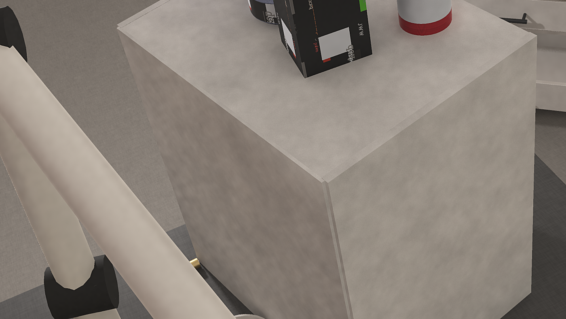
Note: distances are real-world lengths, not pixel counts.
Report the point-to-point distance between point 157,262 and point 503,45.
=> They're about 42.5 cm apart.
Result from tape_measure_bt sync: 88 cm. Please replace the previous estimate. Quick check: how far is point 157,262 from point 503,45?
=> You said it's 88 cm.
